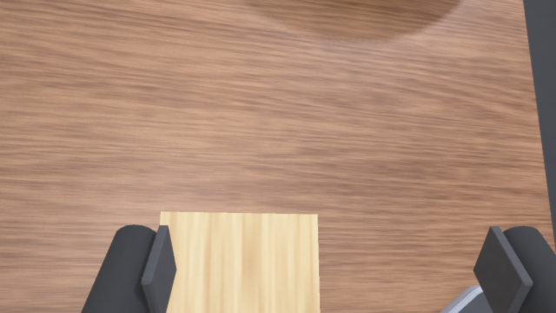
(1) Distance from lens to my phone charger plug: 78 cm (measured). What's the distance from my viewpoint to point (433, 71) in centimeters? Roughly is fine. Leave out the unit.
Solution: 22
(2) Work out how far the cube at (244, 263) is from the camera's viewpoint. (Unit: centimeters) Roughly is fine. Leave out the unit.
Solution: 13
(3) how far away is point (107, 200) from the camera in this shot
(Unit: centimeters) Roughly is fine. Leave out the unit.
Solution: 16
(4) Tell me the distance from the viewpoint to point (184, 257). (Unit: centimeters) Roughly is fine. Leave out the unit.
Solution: 12
